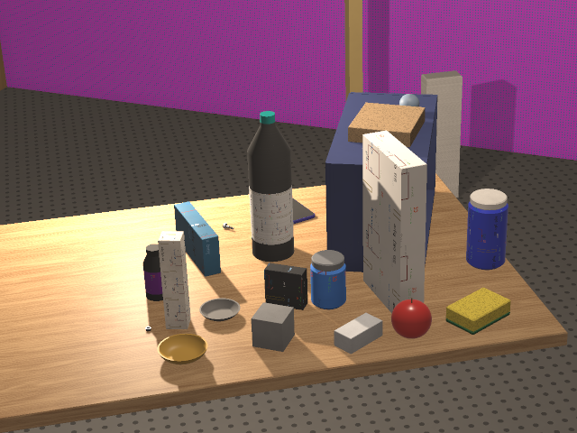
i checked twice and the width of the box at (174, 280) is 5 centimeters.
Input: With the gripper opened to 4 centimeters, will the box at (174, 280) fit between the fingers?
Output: No
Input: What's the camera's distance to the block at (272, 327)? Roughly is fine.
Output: Approx. 223 centimeters
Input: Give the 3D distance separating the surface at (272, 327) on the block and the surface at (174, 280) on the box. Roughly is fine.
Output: Approx. 22 centimeters
